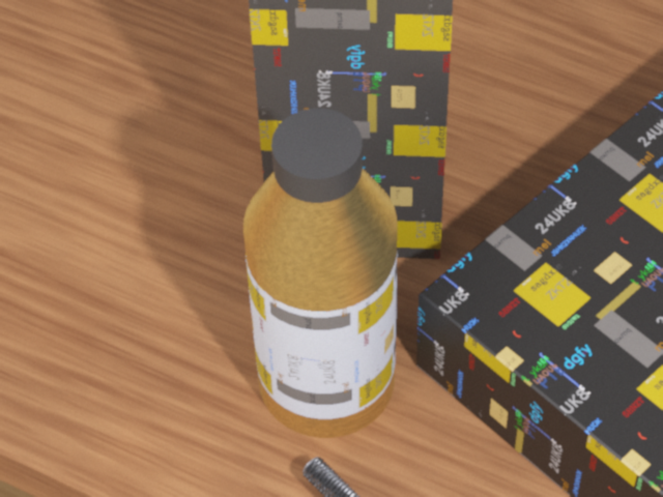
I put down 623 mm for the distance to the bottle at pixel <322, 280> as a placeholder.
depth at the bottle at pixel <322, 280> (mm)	622
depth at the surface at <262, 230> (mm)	625
